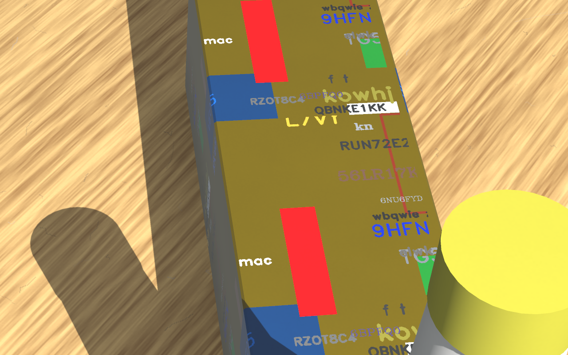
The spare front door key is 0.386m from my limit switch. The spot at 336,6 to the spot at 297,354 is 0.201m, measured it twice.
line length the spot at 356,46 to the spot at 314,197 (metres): 0.096
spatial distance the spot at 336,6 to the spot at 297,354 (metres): 0.201
